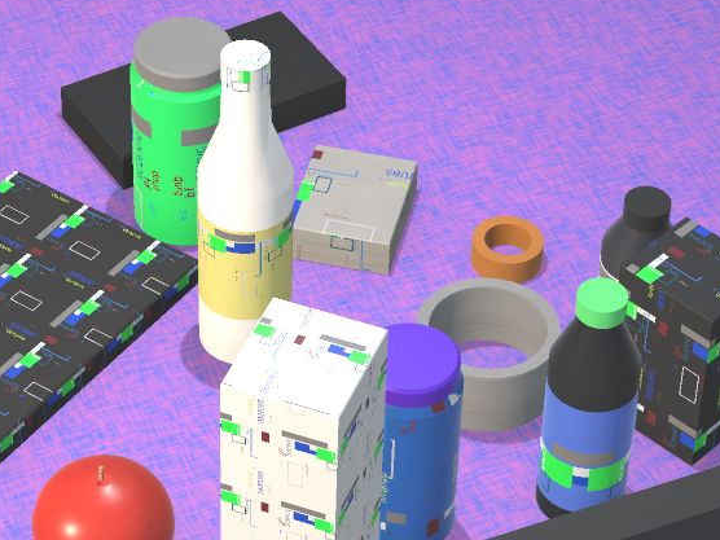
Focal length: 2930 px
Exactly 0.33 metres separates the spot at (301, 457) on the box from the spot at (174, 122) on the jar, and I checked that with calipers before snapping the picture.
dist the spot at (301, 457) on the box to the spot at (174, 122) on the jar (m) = 0.33
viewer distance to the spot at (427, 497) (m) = 1.56
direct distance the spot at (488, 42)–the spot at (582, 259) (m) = 0.22
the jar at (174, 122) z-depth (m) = 1.7
